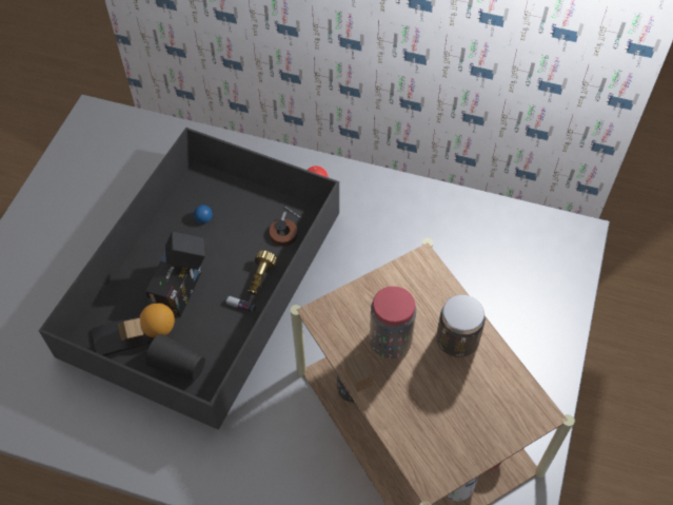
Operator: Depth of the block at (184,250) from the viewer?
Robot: ~6.1 ft
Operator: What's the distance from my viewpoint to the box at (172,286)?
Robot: ~6.2 ft
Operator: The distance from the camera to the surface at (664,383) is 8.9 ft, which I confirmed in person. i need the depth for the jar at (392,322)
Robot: ~4.8 ft
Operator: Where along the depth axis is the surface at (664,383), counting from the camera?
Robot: 8.9 ft
